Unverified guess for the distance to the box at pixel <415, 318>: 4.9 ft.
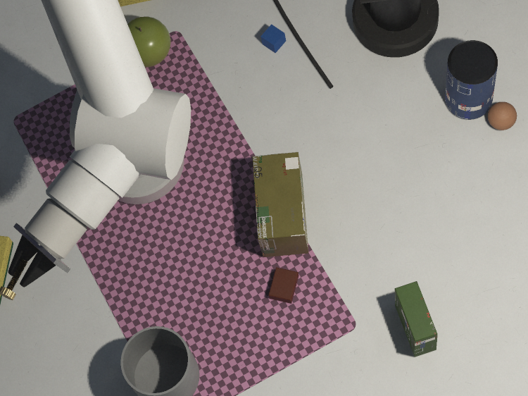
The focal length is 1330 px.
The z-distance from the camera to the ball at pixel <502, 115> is 6 ft.
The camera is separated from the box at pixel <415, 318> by 5.6 ft.
